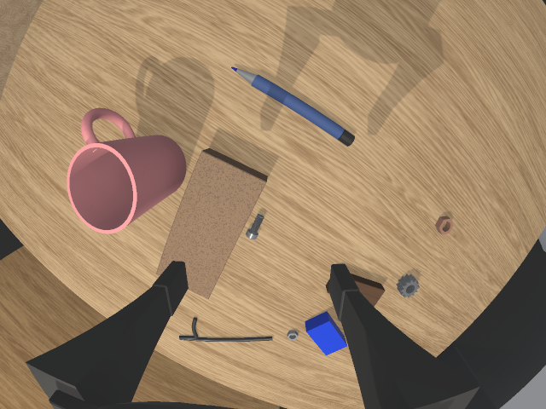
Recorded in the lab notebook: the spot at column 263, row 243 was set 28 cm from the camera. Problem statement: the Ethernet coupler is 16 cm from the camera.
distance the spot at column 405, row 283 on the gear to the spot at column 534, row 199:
26 cm
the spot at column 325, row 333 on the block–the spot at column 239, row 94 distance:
29 cm
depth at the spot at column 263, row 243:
28 cm
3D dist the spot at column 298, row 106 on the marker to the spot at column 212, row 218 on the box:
13 cm
